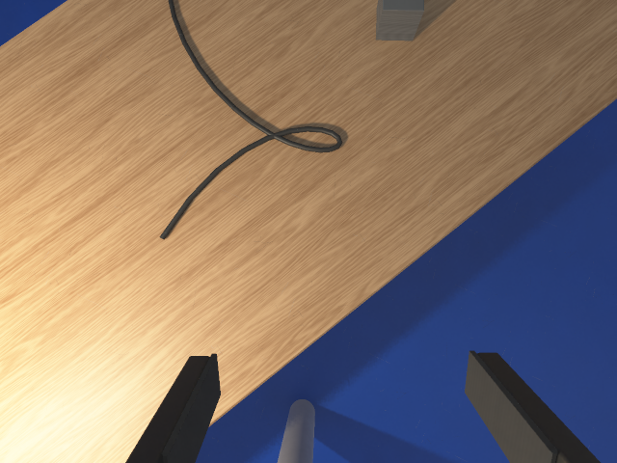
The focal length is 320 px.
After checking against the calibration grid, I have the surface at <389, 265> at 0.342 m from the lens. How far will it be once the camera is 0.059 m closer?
0.283 m
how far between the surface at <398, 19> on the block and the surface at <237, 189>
0.259 m
